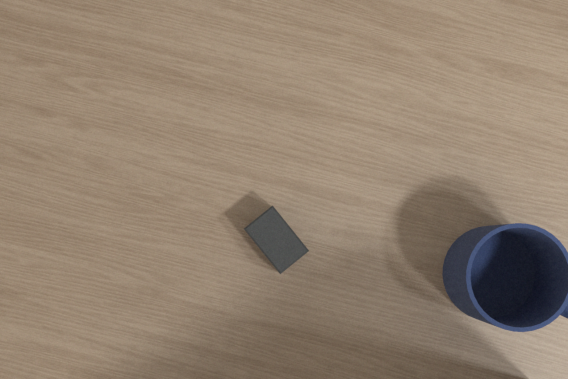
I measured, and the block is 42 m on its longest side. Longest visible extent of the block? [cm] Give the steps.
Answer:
42 m can't be right, so I'll go by the picture.
Depth ≈ 69.0 cm
Opposite edges: (258, 217), (294, 262)
Span in pixels = √((294 - 258)² + (262 - 217)²) = 58 px
Focal length ≈ 950 px
Physical span = depth · span in pixels / focal length = 69.0 · 58 / 950 = 4.2 cm
